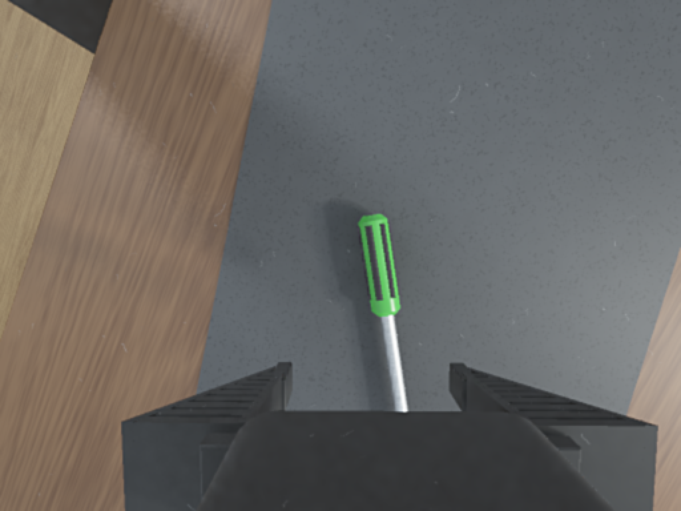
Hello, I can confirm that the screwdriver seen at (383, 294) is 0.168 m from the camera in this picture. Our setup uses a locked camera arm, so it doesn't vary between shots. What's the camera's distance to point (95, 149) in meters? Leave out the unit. 0.179
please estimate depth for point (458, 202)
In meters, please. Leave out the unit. 0.176
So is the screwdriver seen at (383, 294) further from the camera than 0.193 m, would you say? No
